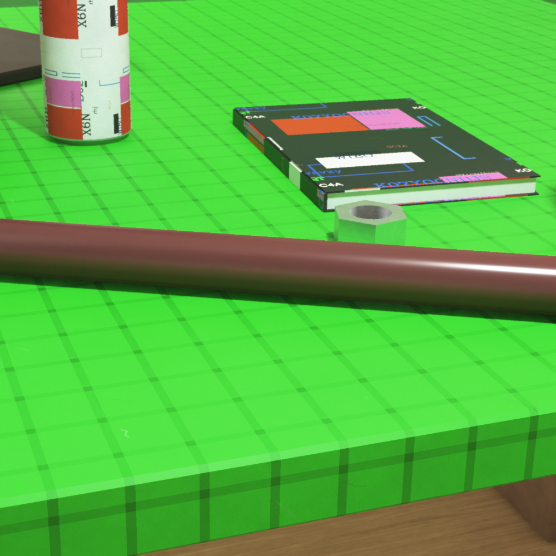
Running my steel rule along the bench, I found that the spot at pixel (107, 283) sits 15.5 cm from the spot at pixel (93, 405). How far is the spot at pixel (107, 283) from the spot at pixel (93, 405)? 15.5 cm
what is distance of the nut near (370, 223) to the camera 75.6 cm
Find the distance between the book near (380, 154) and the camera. 93.1 cm
